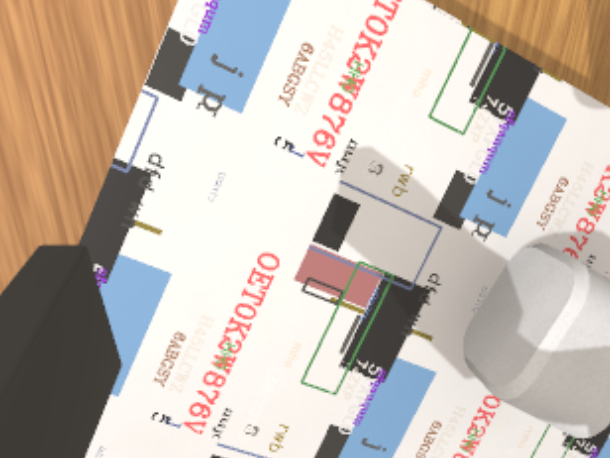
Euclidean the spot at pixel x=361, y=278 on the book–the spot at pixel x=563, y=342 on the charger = 0.057 meters
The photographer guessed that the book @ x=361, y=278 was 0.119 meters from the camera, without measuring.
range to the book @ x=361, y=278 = 0.185 meters
